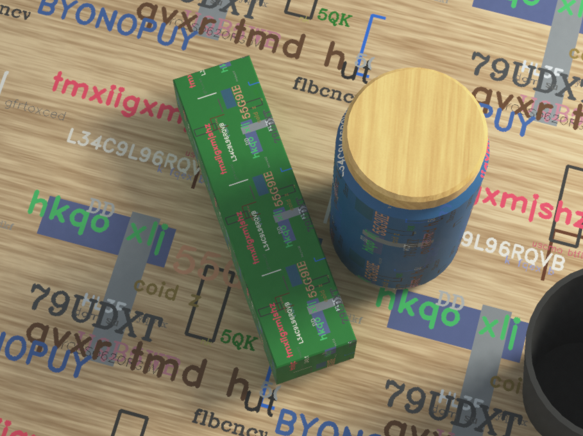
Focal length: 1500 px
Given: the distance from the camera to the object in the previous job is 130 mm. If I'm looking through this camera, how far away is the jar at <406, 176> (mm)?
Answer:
713 mm
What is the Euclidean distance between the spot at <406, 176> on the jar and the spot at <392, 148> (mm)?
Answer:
16 mm
